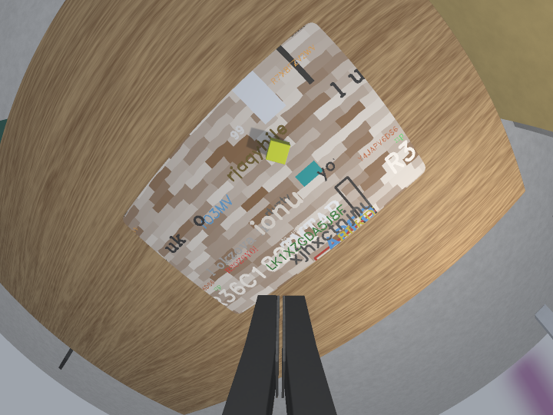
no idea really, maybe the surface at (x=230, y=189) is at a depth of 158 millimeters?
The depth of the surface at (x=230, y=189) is 359 millimeters.
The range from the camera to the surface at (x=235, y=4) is 262 millimeters.
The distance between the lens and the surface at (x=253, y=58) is 292 millimeters.
